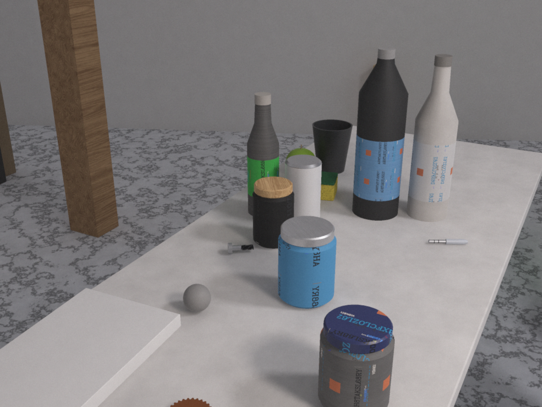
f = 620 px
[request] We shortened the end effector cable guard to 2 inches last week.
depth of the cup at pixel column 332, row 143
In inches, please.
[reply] about 53.2 inches
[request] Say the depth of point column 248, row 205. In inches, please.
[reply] about 47 inches
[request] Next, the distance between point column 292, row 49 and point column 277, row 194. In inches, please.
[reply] about 128.1 inches
